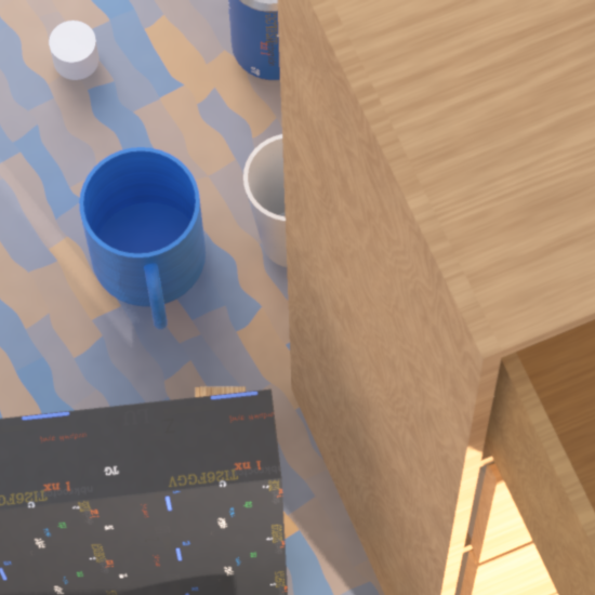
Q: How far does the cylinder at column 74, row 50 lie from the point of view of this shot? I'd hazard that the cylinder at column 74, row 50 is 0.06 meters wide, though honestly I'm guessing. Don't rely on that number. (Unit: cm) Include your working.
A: Real size ≈ 3.5 cm
Endpoints: (52, 54), (97, 45)
Apparent size = √((97 − 52)² + (54 − 45)²) = 46 px
Focal length ≈ 2450 px
Distance = focal length × real size / apparent size = 2450 × 3.5 / 46 = 186.4 cm
